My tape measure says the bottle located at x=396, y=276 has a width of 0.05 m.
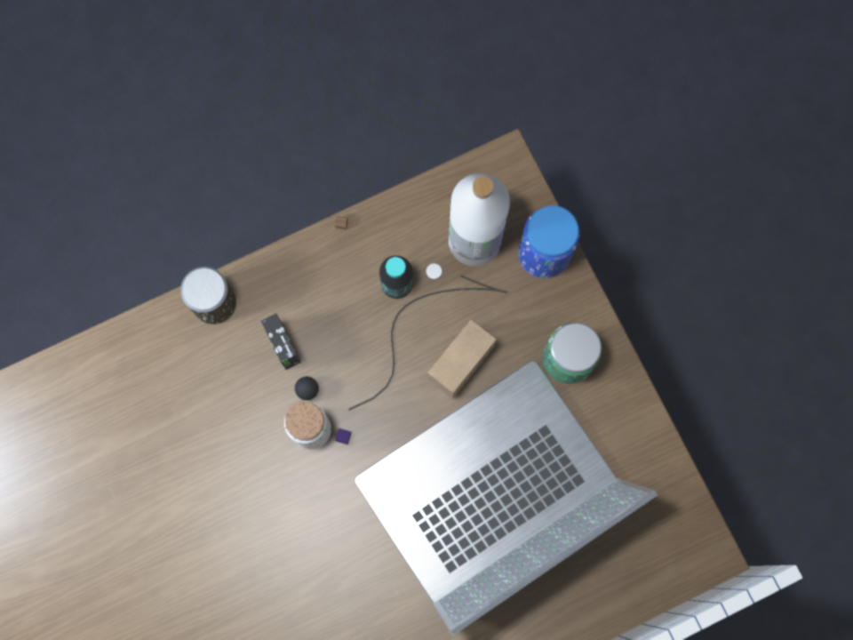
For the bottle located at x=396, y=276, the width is 0.05 m.
